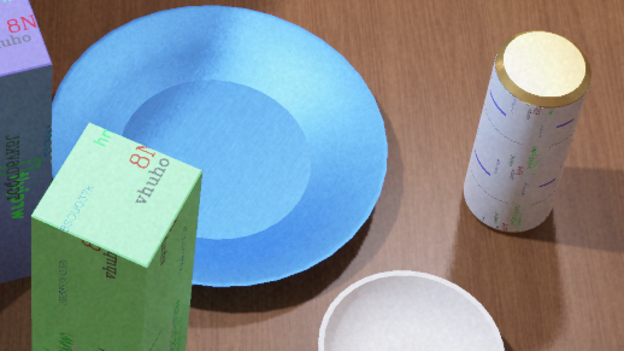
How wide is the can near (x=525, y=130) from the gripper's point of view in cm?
5 centimeters
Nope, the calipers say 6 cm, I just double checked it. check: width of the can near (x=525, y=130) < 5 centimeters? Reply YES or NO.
NO
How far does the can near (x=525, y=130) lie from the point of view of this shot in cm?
149 centimeters
